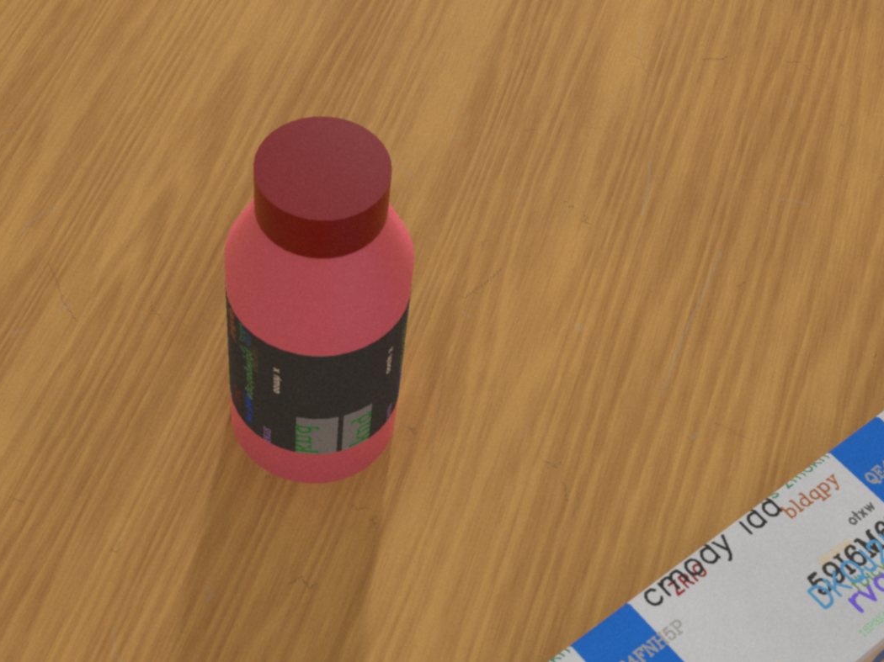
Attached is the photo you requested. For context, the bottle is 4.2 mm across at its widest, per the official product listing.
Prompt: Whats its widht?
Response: 4.2 mm can't be right. It looks like about 4.2 cm.

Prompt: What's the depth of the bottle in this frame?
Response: 33.8 cm.

